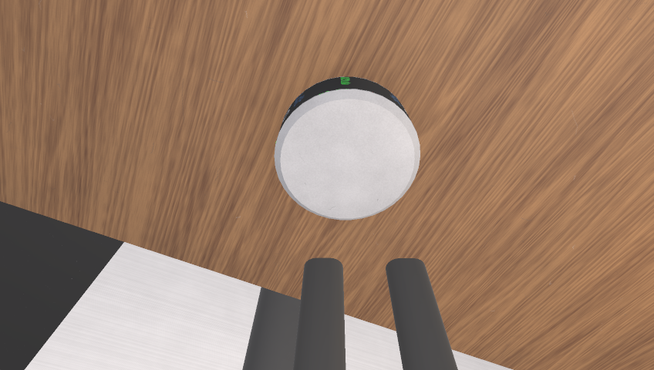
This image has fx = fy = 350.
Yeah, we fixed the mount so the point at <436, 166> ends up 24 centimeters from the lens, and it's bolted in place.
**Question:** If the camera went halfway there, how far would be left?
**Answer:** 12 centimeters

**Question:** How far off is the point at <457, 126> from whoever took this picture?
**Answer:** 22.5 centimeters

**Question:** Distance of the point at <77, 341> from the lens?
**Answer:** 52.7 centimeters

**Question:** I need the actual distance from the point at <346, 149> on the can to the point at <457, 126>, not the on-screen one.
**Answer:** 8.1 centimeters

